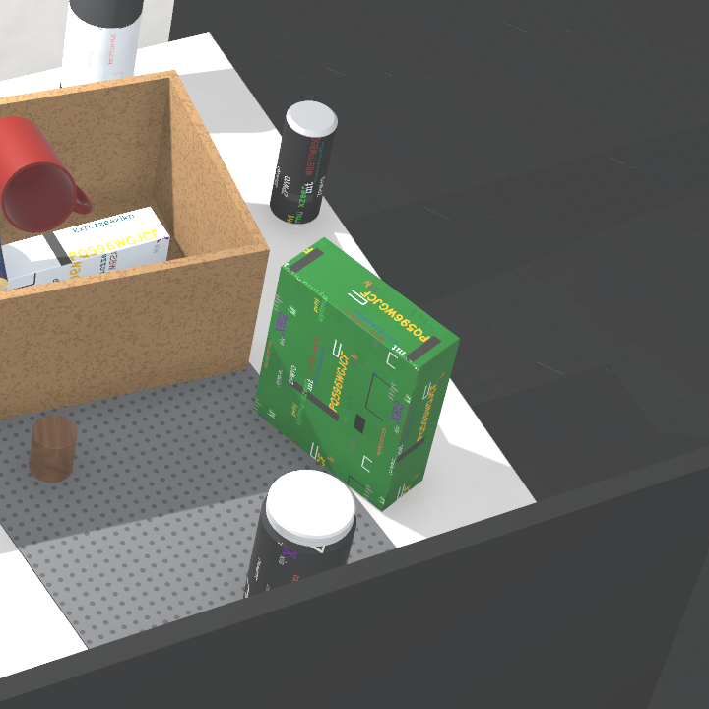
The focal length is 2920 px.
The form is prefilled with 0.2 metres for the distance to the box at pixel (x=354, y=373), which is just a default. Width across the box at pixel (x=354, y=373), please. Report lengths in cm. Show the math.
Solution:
Depth ~ 275.8 cm
Endpoints: (271, 313), (434, 434)
Size in the image = sqrt((434 - 271)**2 + (434 - 313)**2) = 203 px
Real size = depth * size in the image / focal length = 275.8 * 203 / 2920 = 19.2 cm
